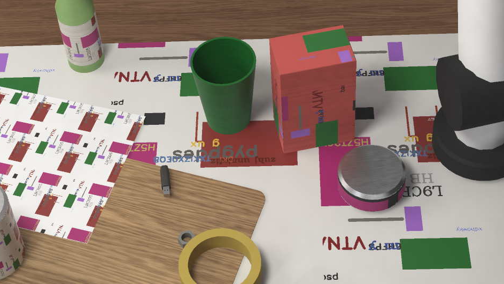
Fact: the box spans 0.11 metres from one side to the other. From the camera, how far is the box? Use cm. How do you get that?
Physical size ≈ 11.0 cm (given)
Endpoints: (272, 96), (355, 81)
Size in pixels = √((355 - 272)² + (96 - 81)²) = 84 px
Focal length ≈ 1150 px
Distance from the camera = focal length · physical size / size in pixels = 1150 · 11.0 / 84 = 150.6 cm
